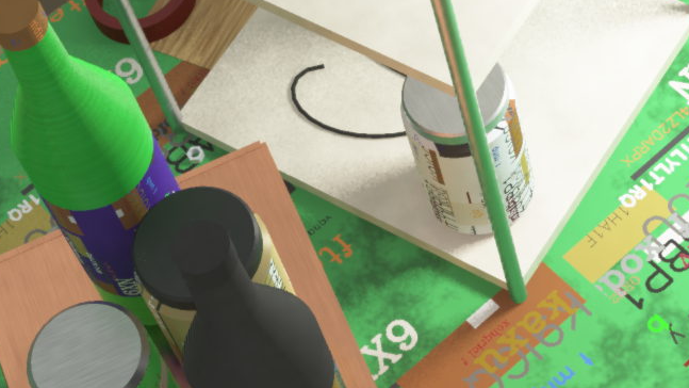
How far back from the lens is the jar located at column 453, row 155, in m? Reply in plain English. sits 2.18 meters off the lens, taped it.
The camera is 2.18 metres from the jar located at column 453, row 155.

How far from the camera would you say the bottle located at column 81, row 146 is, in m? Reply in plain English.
The depth is 1.63 metres.

